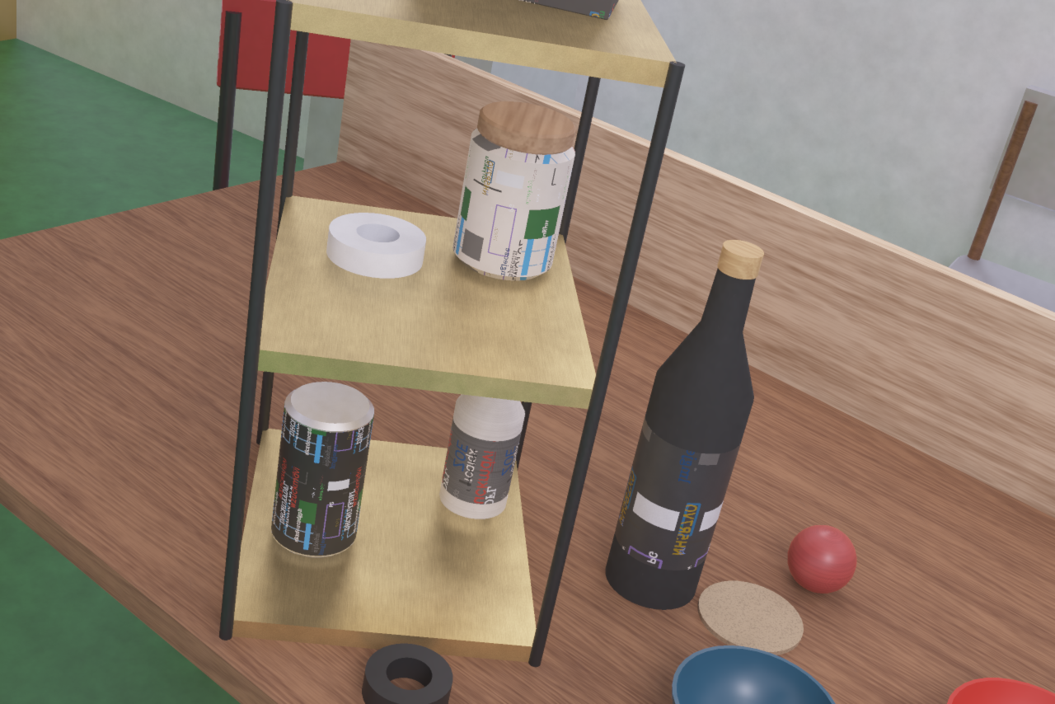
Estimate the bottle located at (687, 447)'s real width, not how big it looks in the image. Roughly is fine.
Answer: Something like 7 centimetres.
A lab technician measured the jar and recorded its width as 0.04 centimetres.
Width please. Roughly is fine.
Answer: About 7 centimetres, going by the photo. Is 0.04 centimetres a typo?
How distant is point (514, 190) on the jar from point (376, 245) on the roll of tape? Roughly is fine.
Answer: The distance is about 11 centimetres.
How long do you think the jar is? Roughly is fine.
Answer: Around 13 centimetres, longest side.
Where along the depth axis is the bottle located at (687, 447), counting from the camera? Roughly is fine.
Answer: Roughly 98 centimetres.
